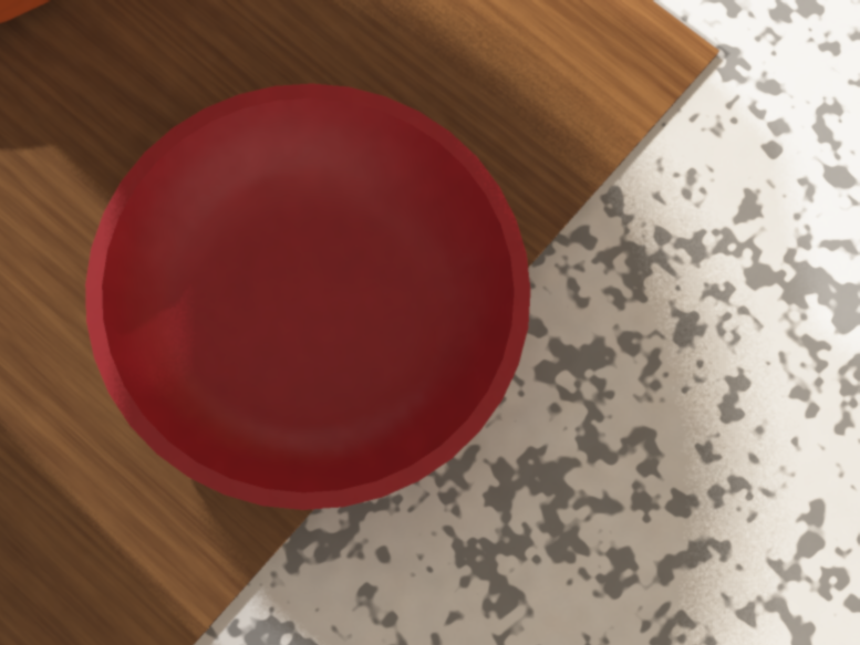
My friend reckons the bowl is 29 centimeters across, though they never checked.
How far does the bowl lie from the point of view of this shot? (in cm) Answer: Maybe 25.4 centimeters.
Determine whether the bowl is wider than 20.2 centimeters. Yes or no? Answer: No
